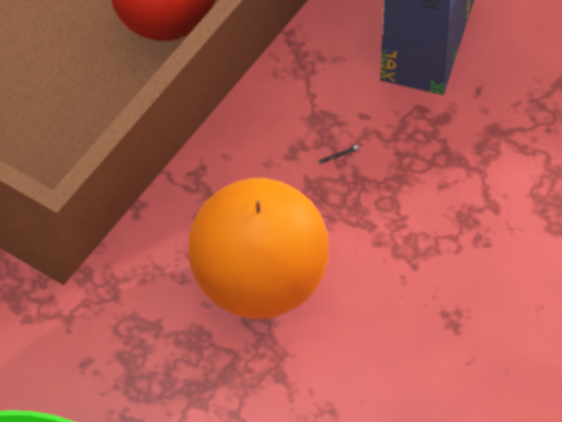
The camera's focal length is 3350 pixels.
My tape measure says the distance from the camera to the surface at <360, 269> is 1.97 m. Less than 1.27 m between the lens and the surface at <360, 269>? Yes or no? No
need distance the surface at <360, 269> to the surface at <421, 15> Approx. 0.15 m
